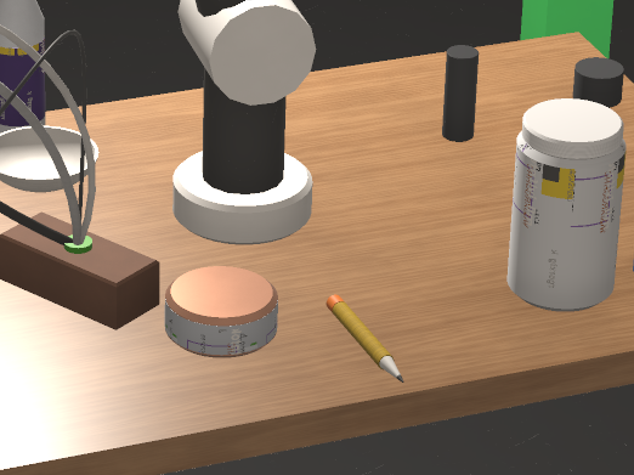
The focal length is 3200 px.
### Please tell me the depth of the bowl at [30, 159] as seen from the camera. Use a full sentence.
In camera coordinates, the bowl at [30, 159] has a depth of 2.65 meters.

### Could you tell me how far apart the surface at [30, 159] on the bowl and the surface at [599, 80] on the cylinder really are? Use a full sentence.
Measured in 3D, the distance from the surface at [30, 159] on the bowl to the surface at [599, 80] on the cylinder is 0.5 meters.

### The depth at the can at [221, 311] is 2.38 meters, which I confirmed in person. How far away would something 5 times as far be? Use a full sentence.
That would be 11.9 meters.

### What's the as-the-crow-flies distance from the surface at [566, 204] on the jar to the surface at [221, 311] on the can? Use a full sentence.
Going straight from the surface at [566, 204] on the jar to the surface at [221, 311] on the can covers 0.27 meters.

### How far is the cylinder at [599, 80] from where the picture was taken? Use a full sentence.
In camera coordinates, the cylinder at [599, 80] has a depth of 2.76 meters.

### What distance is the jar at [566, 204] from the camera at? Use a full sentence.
The jar at [566, 204] has a depth from the camera of 2.41 meters.

